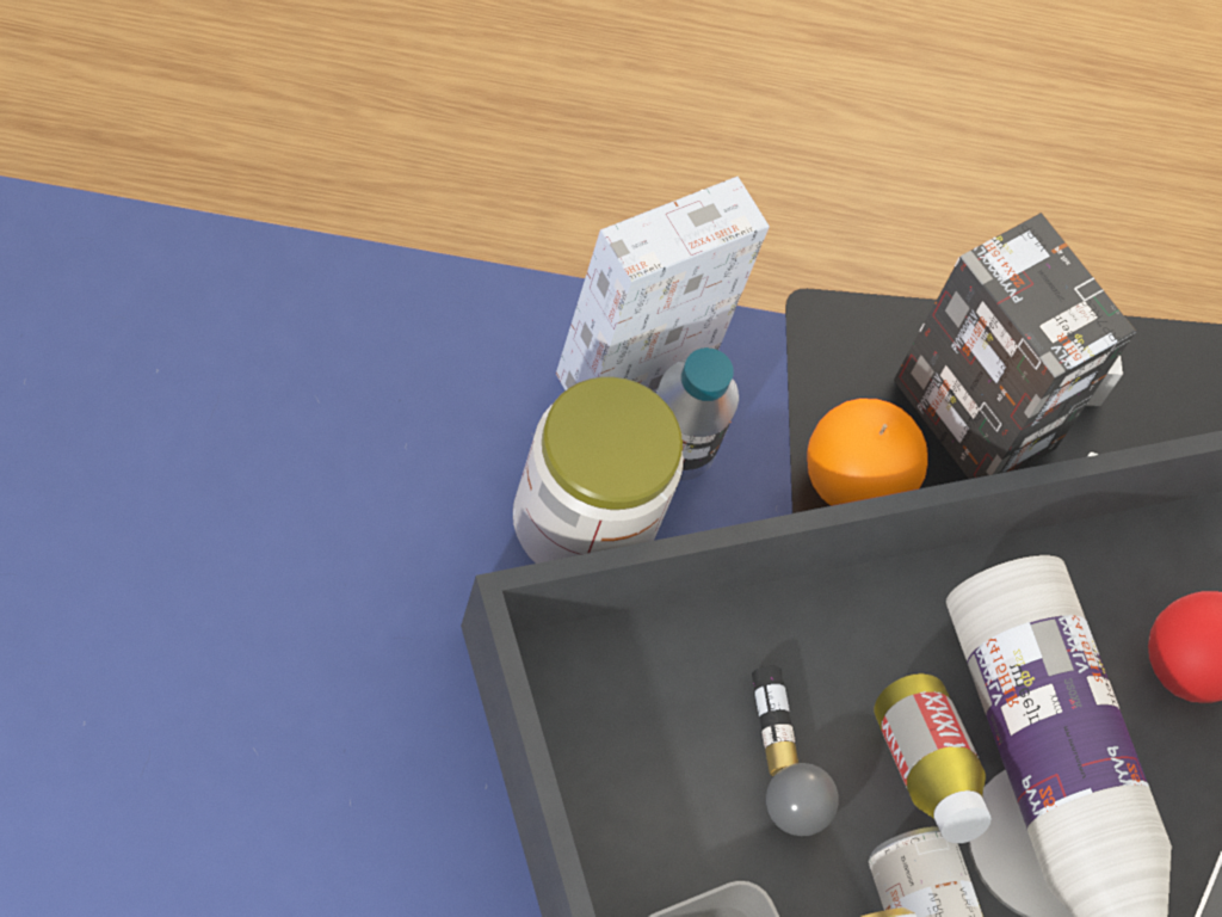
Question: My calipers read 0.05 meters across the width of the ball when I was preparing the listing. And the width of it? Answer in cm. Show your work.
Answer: True size = 5.0 cm (given)
There's nothing to calculate: the width is 5.0 cm.
